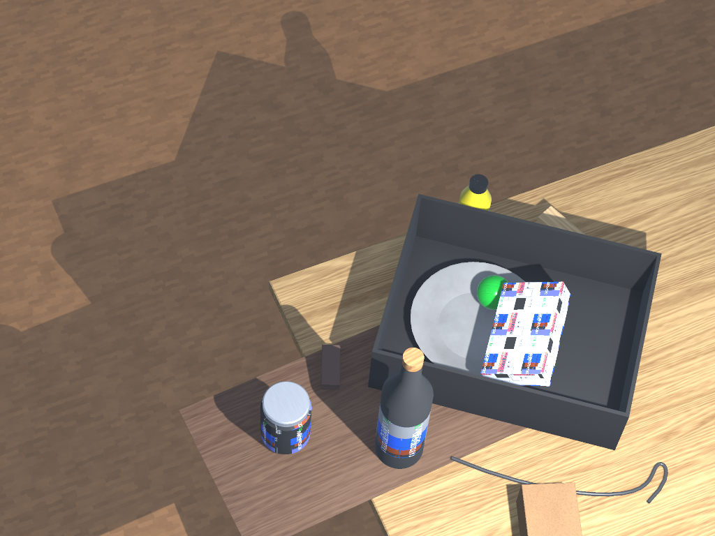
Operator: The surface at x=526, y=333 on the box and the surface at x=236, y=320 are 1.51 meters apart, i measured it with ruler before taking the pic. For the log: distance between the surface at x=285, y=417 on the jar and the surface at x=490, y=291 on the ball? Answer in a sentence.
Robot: It comes to 0.55 meters.
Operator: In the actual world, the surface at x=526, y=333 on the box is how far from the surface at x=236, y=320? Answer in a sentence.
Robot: I get 1.51 meters.
